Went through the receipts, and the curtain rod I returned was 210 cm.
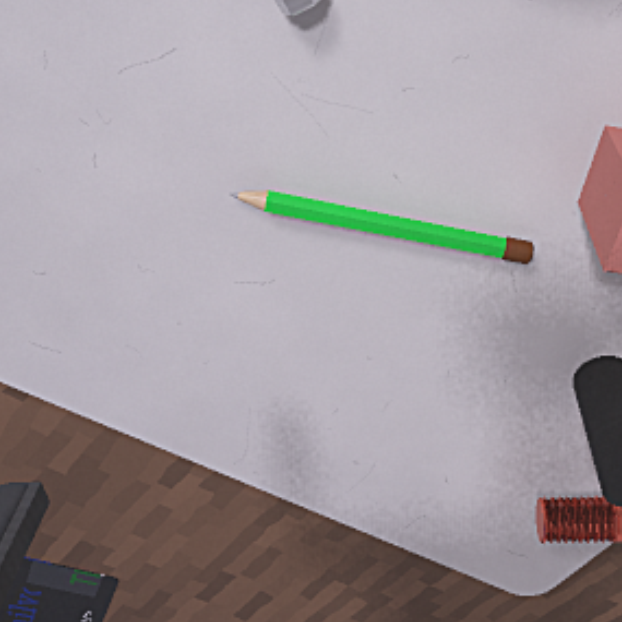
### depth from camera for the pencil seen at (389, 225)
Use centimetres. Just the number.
27

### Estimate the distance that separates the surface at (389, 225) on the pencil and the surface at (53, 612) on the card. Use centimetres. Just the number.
29

